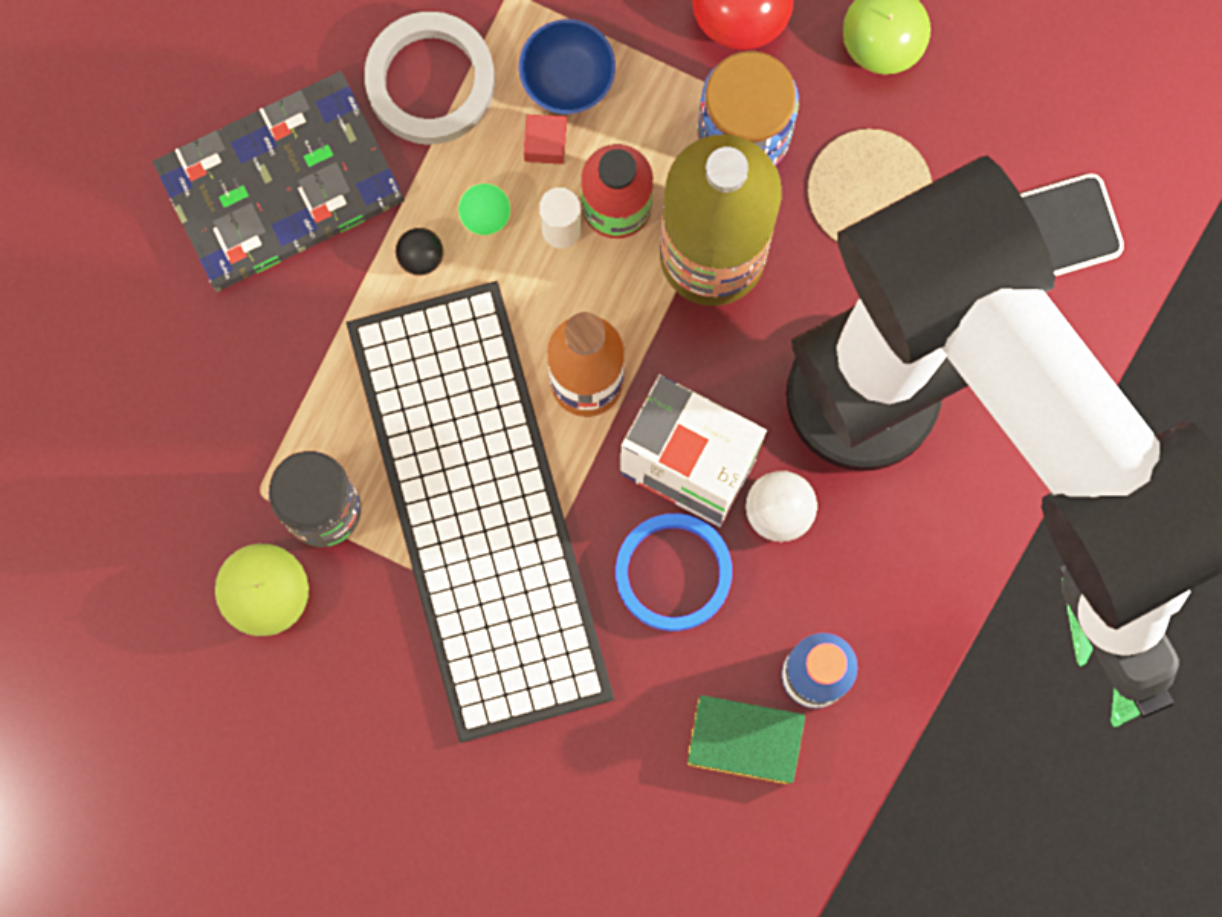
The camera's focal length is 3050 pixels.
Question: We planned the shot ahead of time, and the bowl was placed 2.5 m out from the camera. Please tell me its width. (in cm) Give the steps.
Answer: Depth = 250.0 cm (from the question)
Edges: (518, 66), (614, 66)
Span in the image = 614 - 518 = 96 px
True span = depth * span in the image / focal length = 250.0 * 96 / 3050 = 7.9 cm
